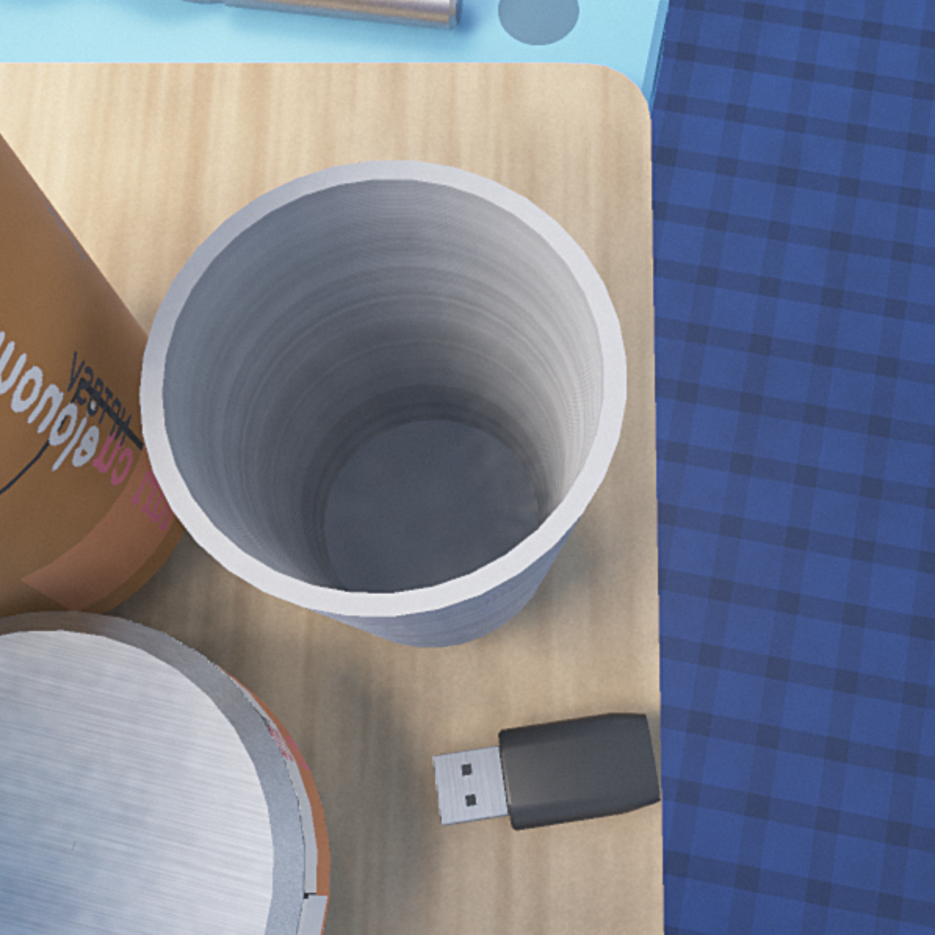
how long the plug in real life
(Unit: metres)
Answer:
0.038m.
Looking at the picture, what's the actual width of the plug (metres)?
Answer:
0.017m.
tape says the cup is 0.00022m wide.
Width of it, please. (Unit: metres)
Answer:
About 0.065m, going by the photo. Is 0.00022m a typo?
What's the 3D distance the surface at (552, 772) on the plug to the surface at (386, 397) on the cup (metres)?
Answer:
0.074m.
